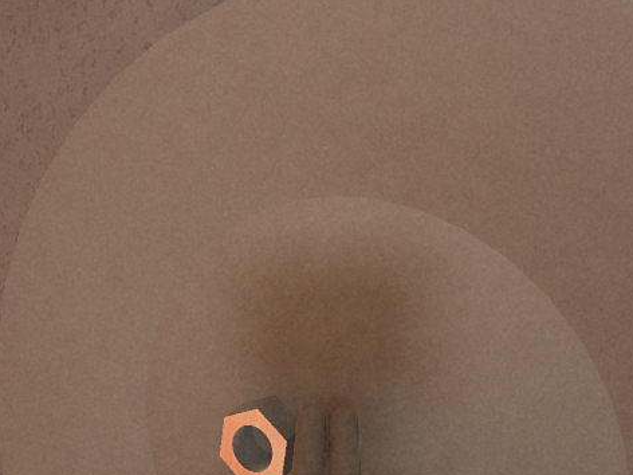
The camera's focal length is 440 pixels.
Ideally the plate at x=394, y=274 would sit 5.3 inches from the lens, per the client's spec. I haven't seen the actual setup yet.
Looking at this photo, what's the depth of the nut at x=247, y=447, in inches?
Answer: The range from the camera to the nut at x=247, y=447 is 4.9 inches.
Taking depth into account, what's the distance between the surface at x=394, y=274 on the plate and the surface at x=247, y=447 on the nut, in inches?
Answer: The distance from the surface at x=394, y=274 on the plate to the surface at x=247, y=447 on the nut is 2.6 inches.
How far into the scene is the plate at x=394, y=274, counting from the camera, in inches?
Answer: The z-distance from the camera to the plate at x=394, y=274 is 4.3 inches.
